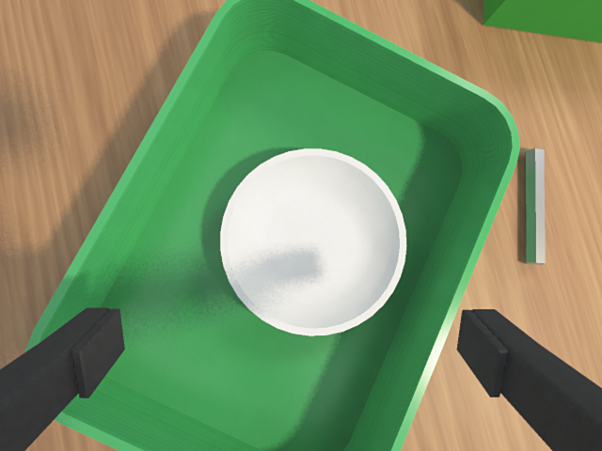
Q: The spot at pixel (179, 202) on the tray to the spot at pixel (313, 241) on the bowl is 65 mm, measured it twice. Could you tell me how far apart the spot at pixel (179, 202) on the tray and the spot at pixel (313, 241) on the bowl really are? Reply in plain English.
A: 65 mm
